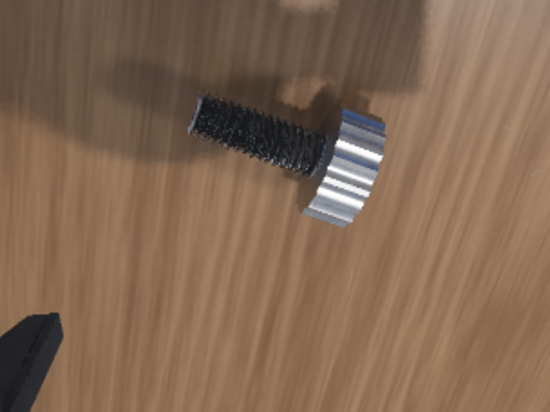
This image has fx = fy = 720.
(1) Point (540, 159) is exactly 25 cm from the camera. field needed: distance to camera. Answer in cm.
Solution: 25 cm
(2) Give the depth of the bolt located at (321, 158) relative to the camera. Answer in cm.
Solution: about 22.2 cm
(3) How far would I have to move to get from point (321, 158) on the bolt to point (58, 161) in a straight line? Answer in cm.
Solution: about 9.4 cm
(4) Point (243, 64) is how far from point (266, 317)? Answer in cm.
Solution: about 10.5 cm
